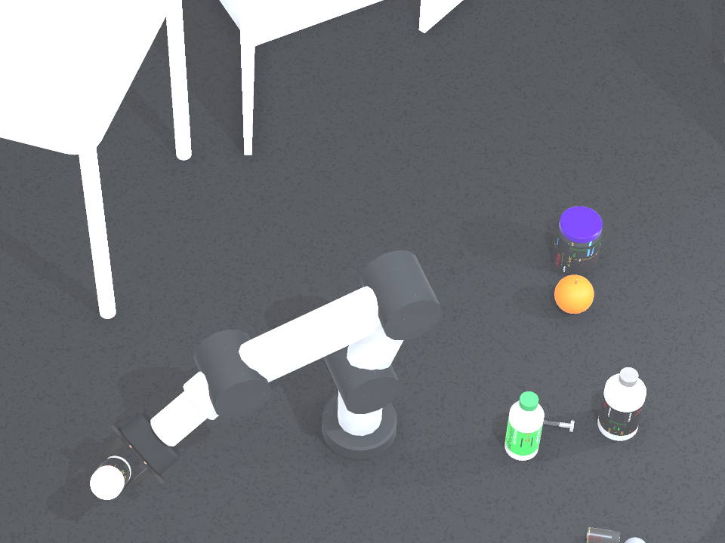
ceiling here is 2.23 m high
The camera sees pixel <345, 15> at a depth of 3.85 m.
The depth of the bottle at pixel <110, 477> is 3.04 m.
